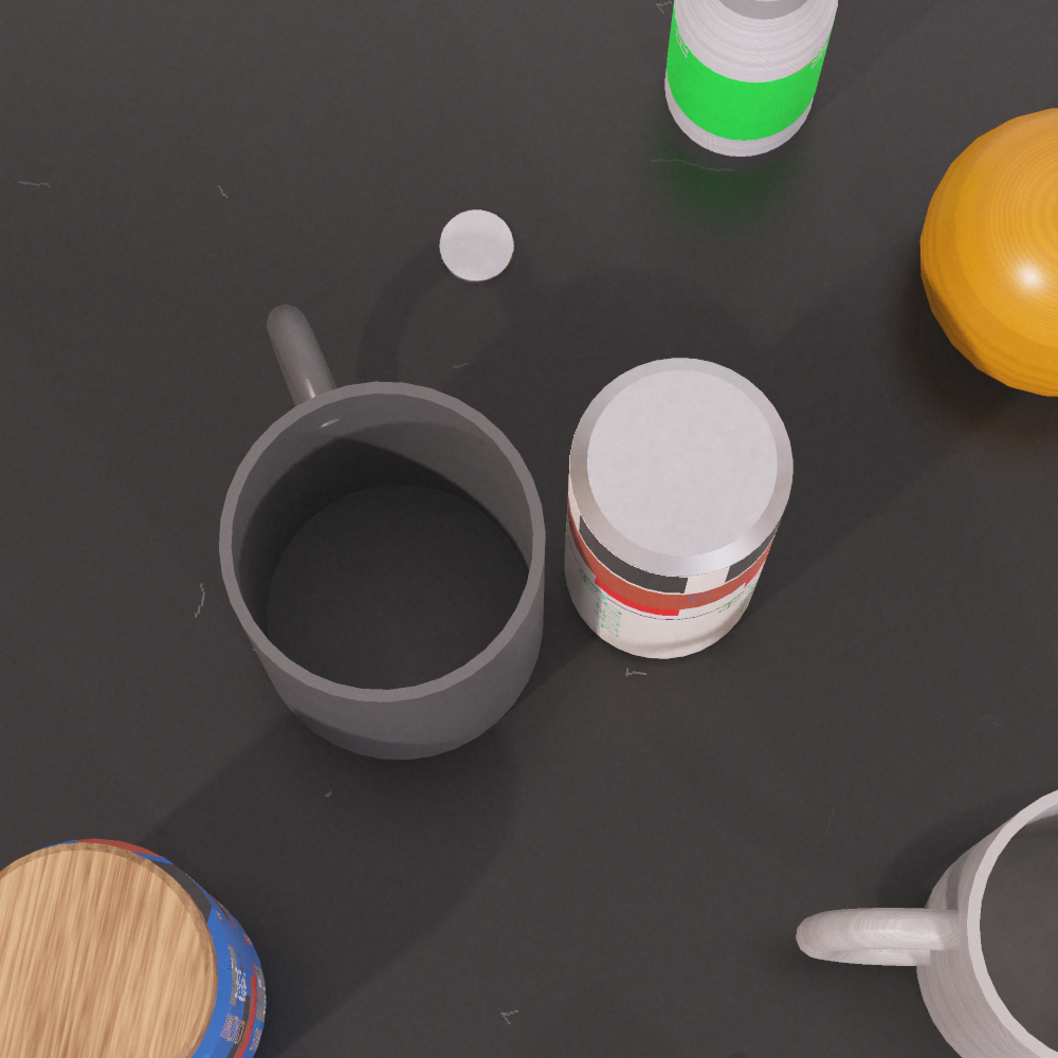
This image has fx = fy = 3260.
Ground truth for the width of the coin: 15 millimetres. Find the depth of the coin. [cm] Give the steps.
Actual size: about 1.5 cm, as given
Opposite edges: (439, 246), (513, 246)
Size in the image = 513 - 439 = 74 px
Depth = focal length * actual size / size in the image = 3260 * 1.5 / 74 = 66.1 cm
